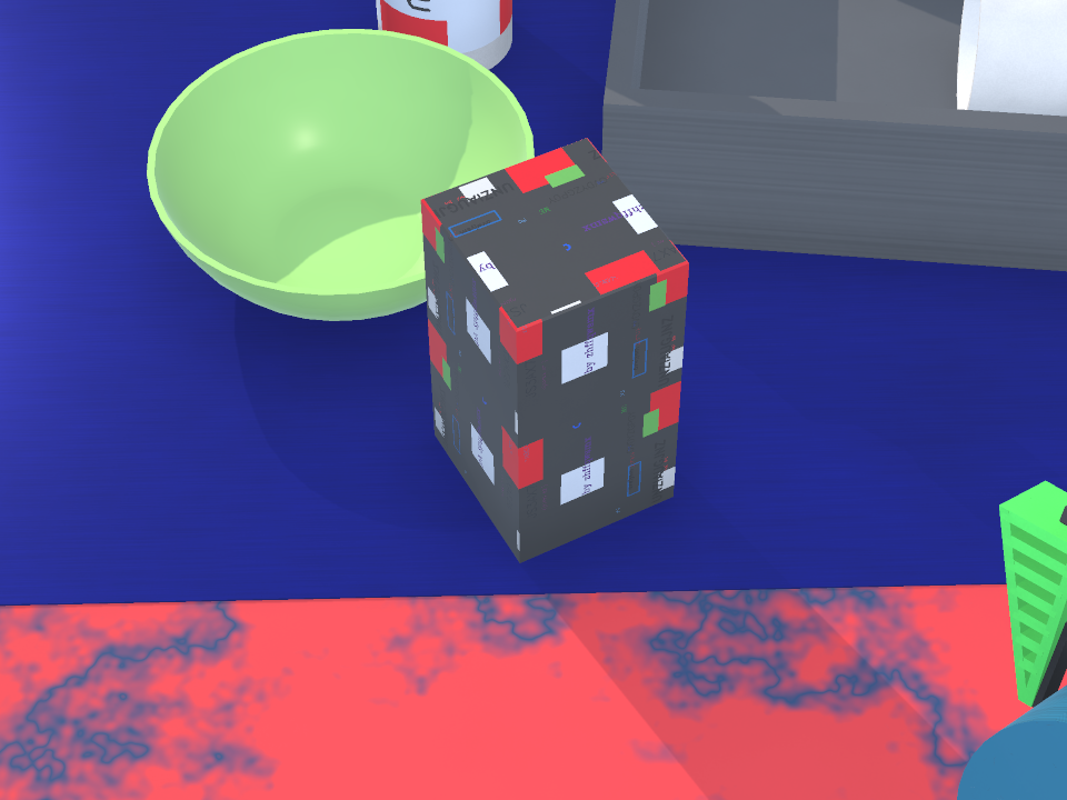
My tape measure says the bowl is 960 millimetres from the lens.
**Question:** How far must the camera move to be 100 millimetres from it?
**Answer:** 860 millimetres

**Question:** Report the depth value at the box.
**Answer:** 750 millimetres

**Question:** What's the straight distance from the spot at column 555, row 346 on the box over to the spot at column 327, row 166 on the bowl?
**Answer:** 245 millimetres

